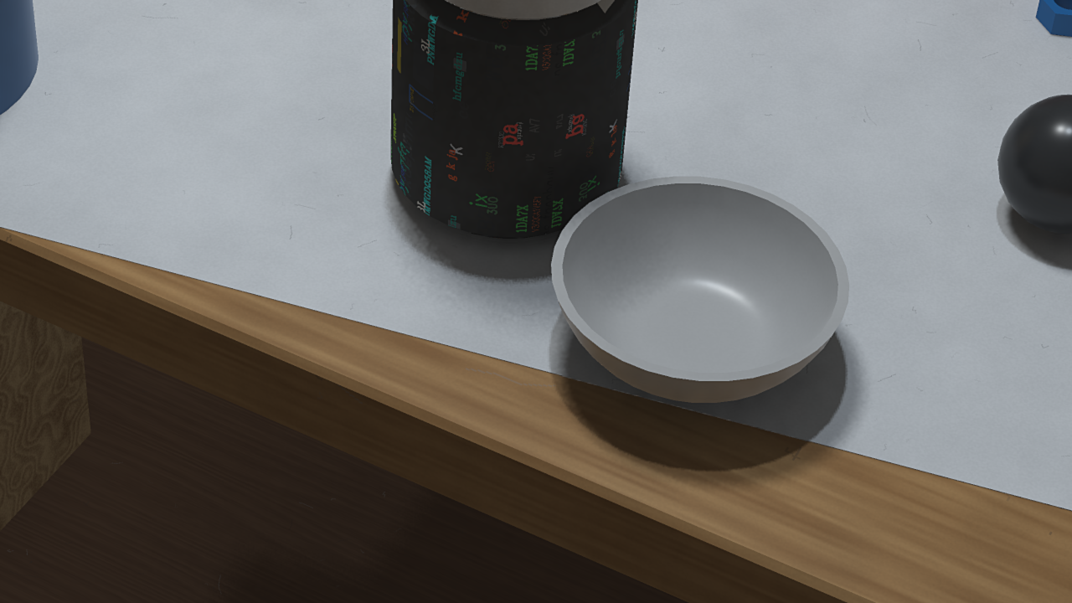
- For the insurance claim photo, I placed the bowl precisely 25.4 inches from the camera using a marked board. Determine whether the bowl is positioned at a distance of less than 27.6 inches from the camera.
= yes
